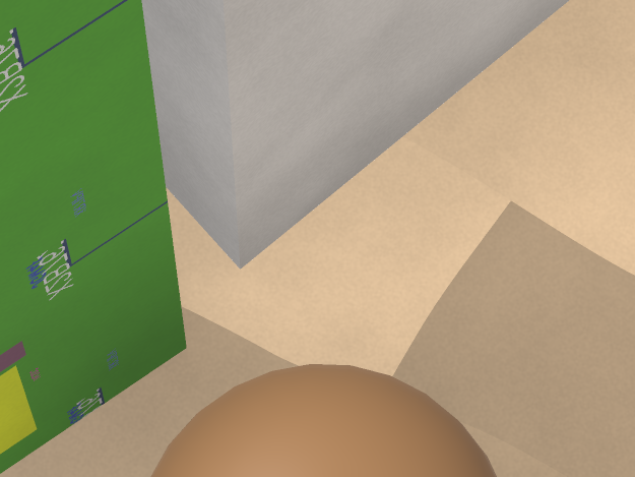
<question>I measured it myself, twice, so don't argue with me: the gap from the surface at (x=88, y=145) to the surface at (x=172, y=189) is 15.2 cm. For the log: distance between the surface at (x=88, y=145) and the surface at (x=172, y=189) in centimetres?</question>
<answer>15.2</answer>
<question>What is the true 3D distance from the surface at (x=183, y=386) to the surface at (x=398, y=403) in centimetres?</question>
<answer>8.2</answer>
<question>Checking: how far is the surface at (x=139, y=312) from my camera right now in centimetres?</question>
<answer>60.5</answer>
